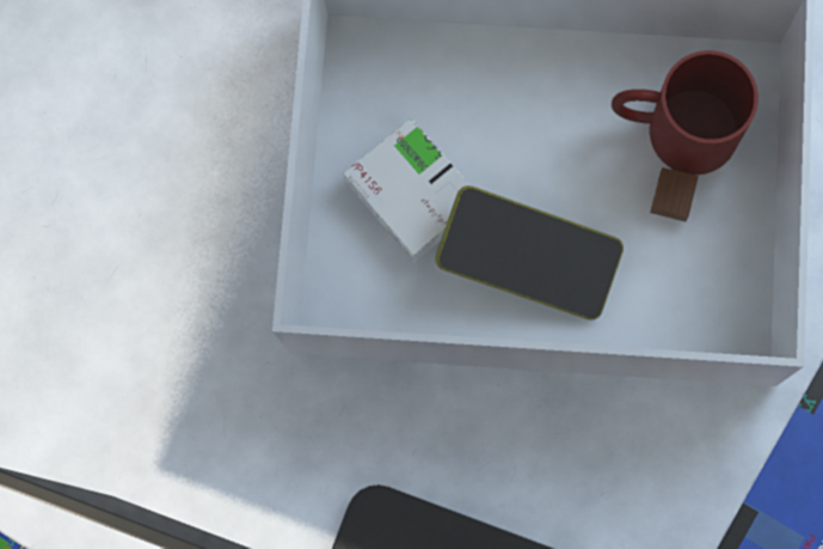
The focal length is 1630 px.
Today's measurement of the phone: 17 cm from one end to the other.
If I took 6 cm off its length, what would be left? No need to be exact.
11 cm.
